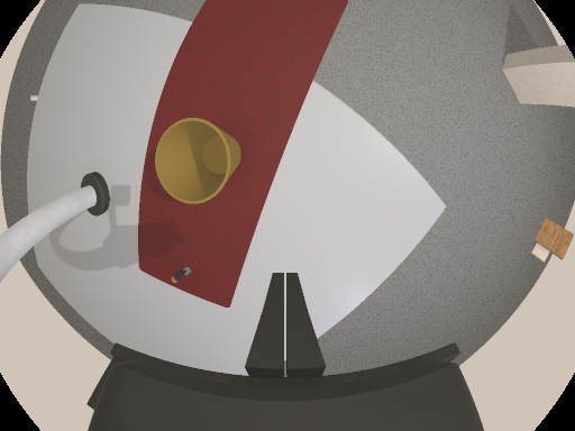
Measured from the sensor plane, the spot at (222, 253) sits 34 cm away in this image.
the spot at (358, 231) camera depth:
32.3 cm
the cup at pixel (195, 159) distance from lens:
26.3 cm
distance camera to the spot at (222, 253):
34 cm
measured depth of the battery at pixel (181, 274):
34.3 cm
